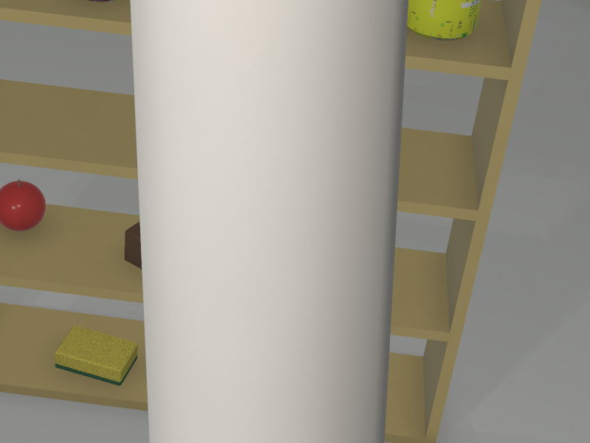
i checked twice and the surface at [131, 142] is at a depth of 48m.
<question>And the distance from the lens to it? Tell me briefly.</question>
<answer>48m can't be right. It looks like about 1.52m.</answer>
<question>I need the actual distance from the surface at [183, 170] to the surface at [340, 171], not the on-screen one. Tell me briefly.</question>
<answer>I'd say 0.035m.</answer>
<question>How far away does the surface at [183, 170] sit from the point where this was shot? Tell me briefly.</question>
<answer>0.281m or so.</answer>
